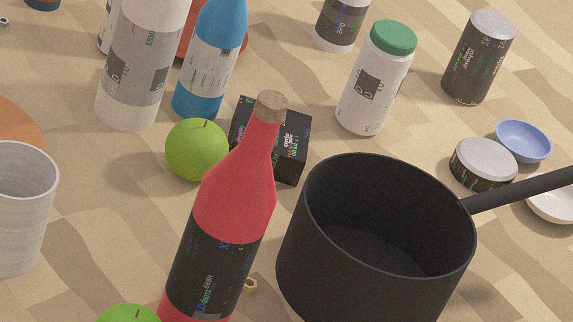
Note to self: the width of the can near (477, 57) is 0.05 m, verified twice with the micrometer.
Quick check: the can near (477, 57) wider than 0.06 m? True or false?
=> False
